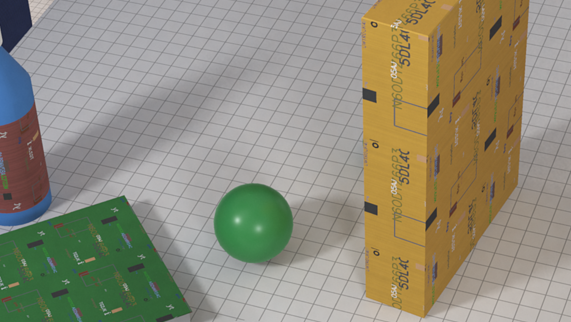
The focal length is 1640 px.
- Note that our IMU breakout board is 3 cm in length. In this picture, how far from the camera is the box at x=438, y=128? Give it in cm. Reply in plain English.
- In camera coordinates, the box at x=438, y=128 has a depth of 122 cm.
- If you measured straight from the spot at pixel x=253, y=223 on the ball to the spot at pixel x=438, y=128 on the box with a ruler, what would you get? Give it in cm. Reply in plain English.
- In the real scene, the spot at pixel x=253, y=223 on the ball and the spot at pixel x=438, y=128 on the box are separated by 20 cm, point to point.
